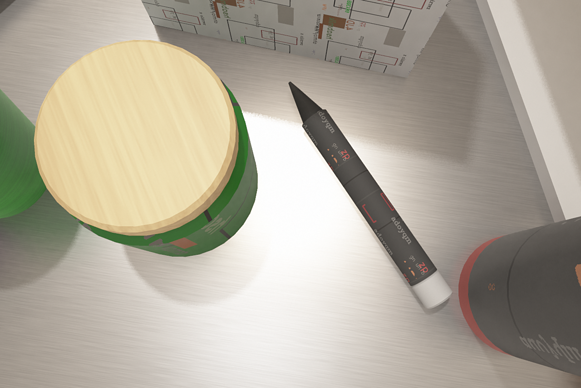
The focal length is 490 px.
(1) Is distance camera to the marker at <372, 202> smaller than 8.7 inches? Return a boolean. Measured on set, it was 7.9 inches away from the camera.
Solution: true
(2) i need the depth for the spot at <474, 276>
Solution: ~7.5 inches
